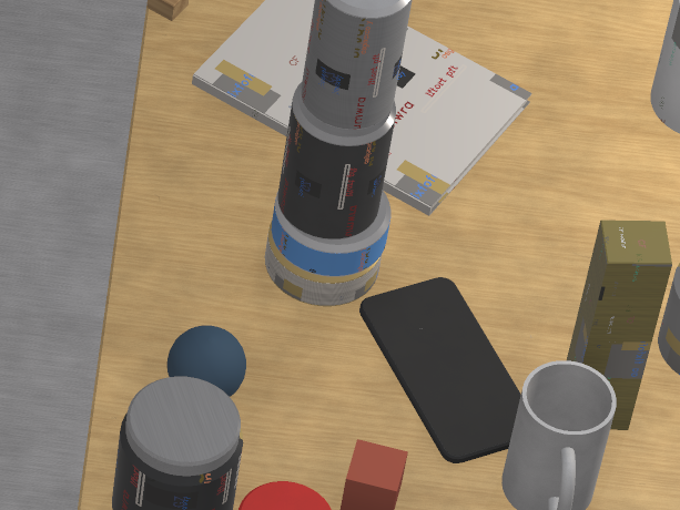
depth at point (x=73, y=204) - 4 m.
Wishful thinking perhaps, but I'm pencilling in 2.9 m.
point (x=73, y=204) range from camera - 4 m.
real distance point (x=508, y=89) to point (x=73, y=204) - 0.8 m.
